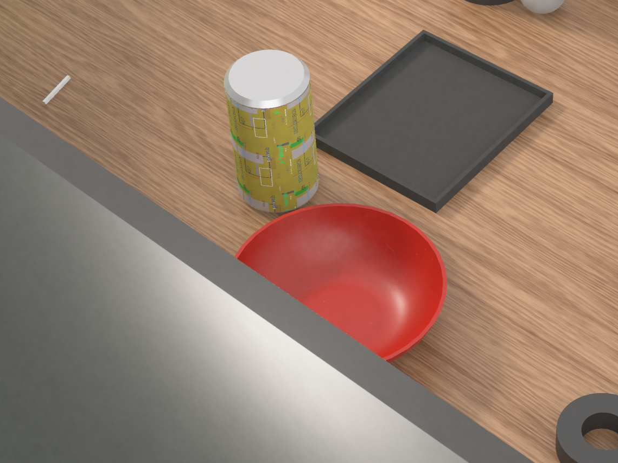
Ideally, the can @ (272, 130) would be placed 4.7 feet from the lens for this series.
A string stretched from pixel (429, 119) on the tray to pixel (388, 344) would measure 0.8 feet.
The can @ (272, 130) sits 4.3 feet from the camera.
